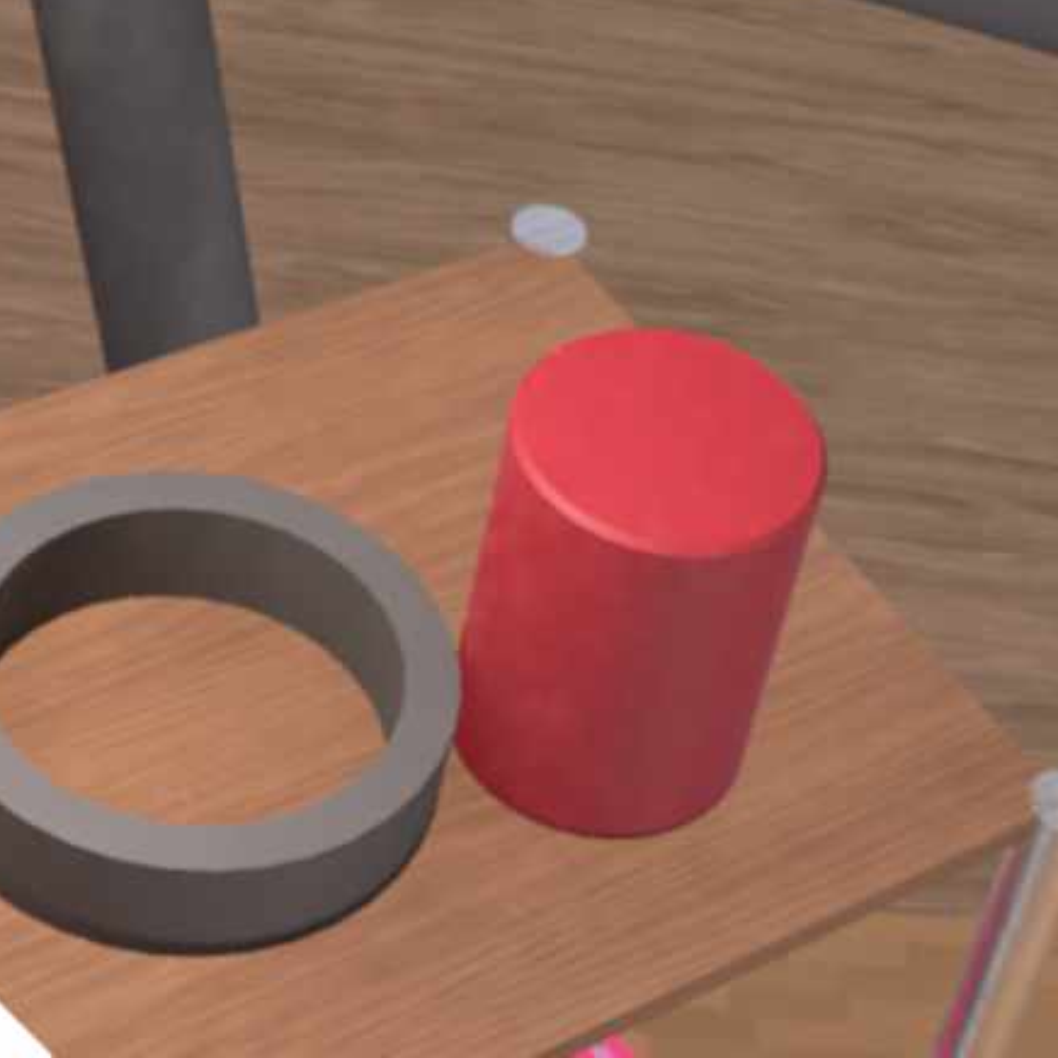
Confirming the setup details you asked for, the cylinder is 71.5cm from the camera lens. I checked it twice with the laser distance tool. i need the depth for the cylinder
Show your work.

Distance ~ 71.5 cm (your figure)
Answer: 71.5 cm
